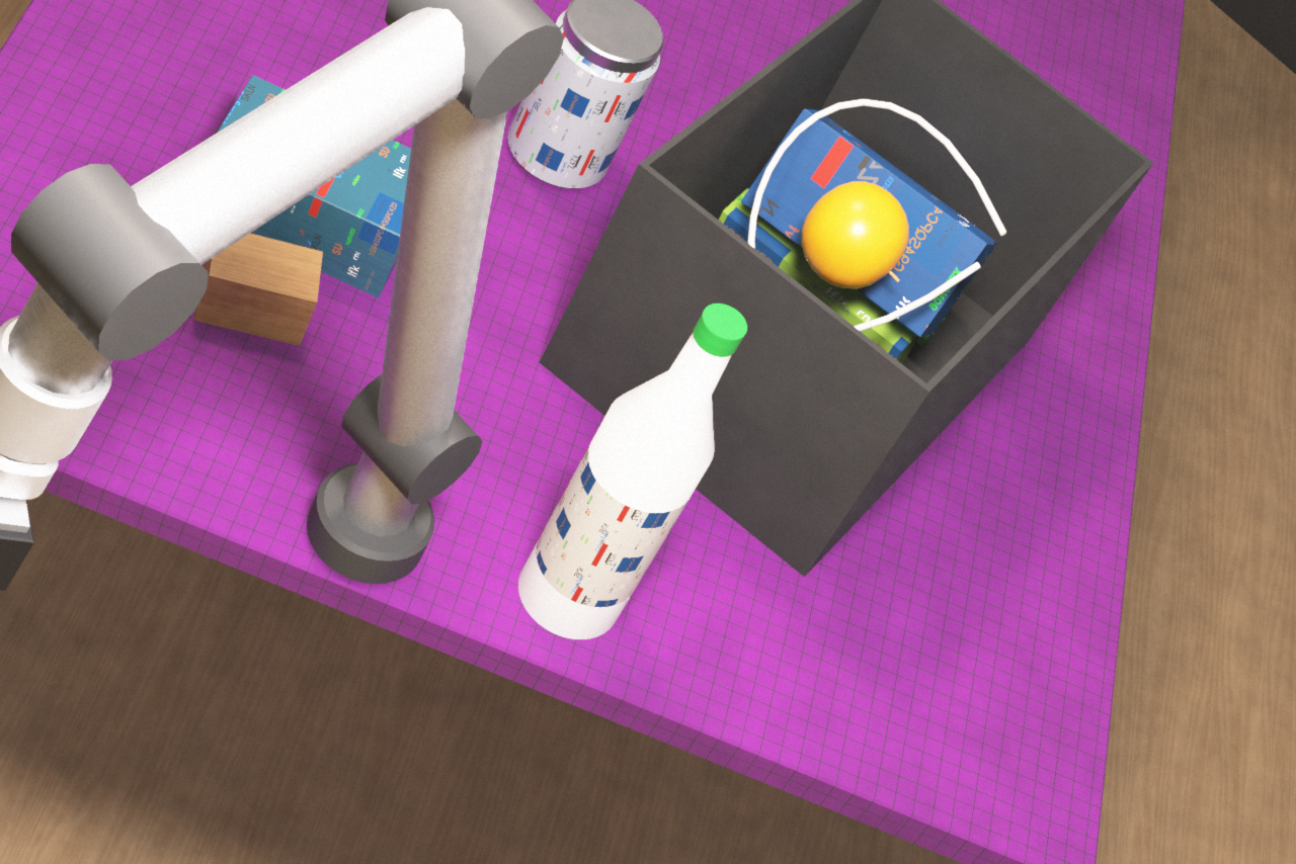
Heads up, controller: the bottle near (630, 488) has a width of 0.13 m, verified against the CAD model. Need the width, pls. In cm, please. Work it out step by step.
Actual size ≈ 13.0 cm (as stated)
Answer: 13.0 cm
